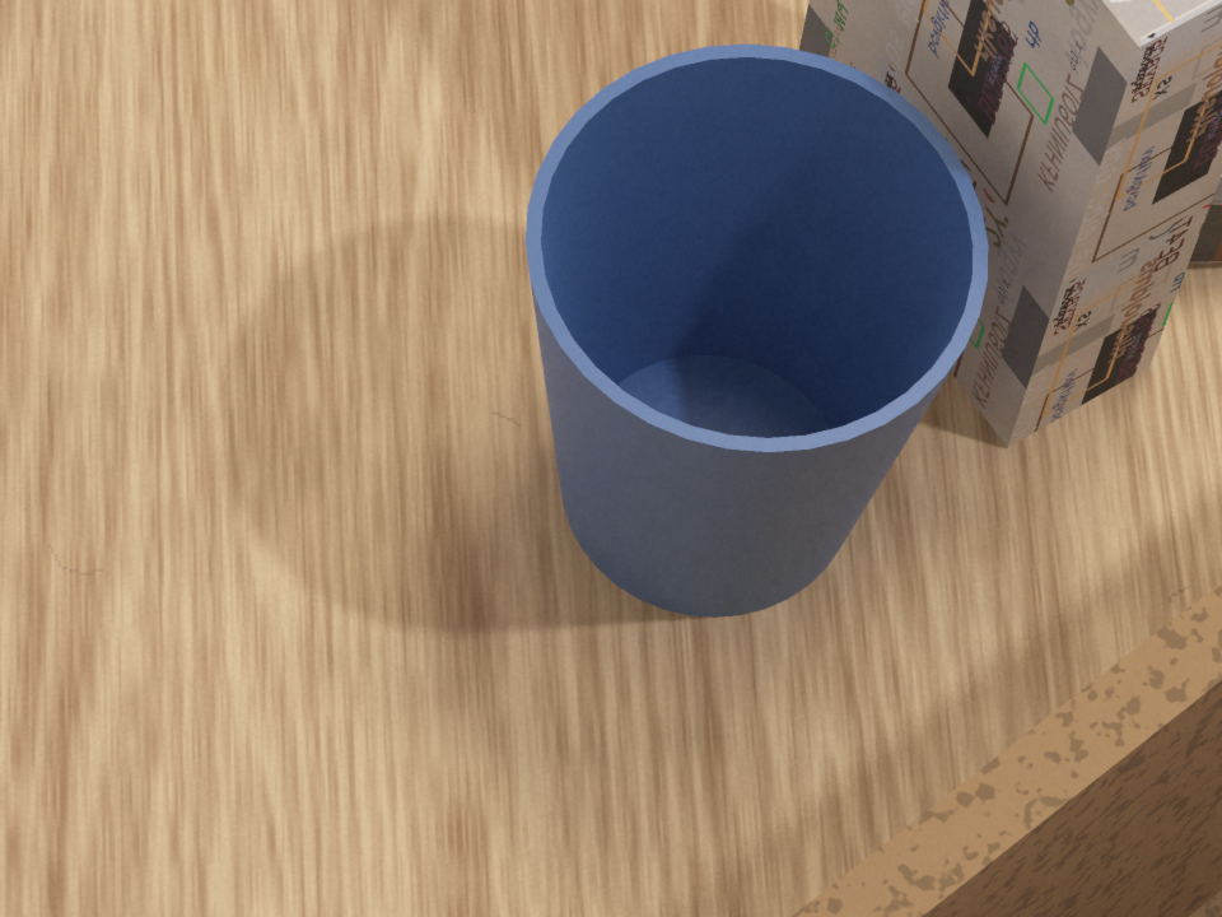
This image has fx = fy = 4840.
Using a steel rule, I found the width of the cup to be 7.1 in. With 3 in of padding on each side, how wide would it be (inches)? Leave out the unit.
13.1
